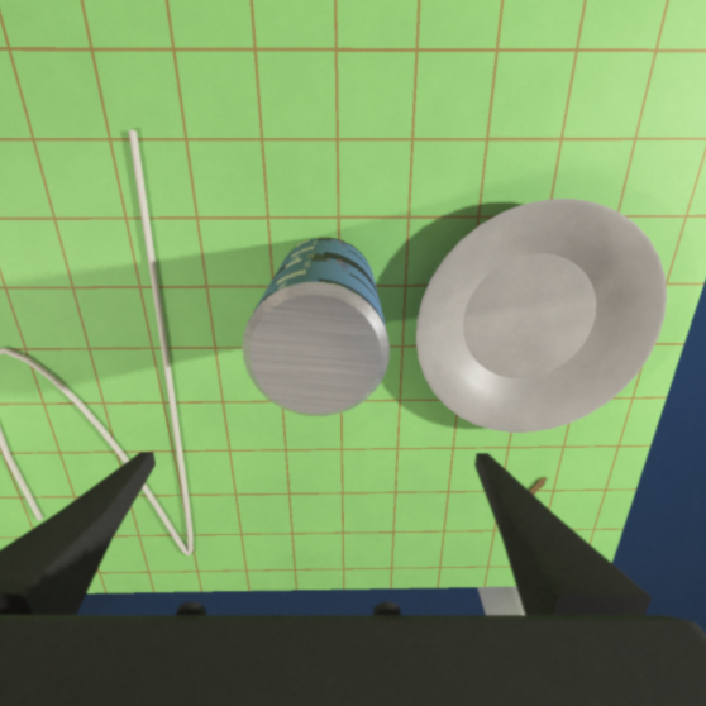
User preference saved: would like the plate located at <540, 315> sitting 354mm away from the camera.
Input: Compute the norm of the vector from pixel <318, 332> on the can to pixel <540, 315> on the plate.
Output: 195mm
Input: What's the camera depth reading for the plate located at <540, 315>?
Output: 314mm
